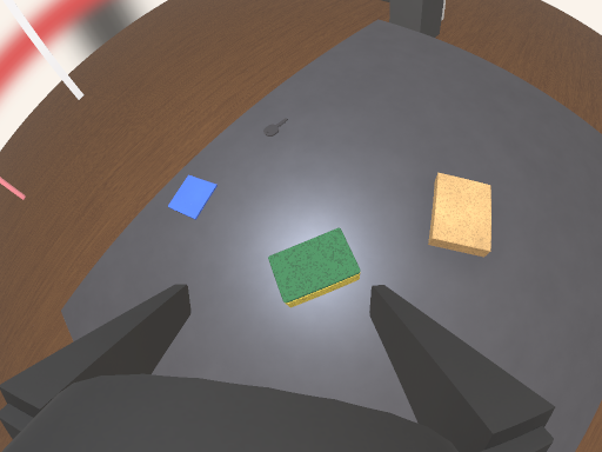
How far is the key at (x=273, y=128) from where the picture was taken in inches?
19.5
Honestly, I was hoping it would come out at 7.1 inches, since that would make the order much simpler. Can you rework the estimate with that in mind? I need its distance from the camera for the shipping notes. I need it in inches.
19.5
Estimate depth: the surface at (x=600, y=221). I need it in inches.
12.4
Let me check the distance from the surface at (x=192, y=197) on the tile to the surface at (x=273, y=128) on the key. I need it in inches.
7.3
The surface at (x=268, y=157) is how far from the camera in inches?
18.6
